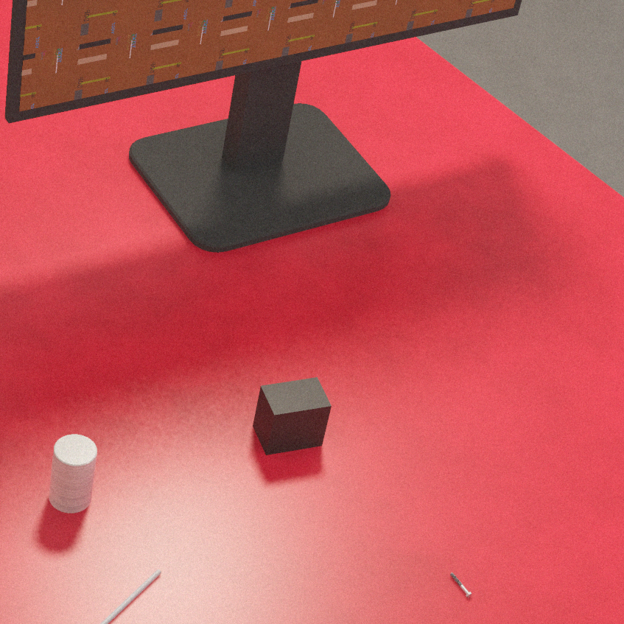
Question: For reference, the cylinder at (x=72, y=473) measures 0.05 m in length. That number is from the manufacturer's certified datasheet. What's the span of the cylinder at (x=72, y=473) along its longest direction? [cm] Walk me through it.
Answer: True size: about 5.0 cm (from the question)
So the length is 5.0 cm.
